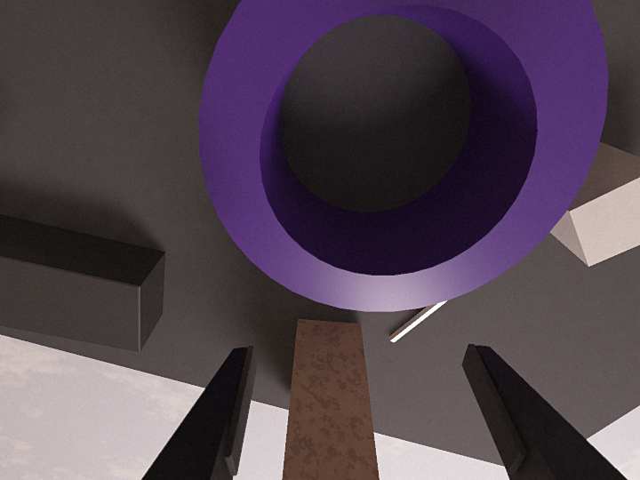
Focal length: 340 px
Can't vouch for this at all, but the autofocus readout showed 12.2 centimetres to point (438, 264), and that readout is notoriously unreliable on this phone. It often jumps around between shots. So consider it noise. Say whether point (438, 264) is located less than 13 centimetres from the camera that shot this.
yes
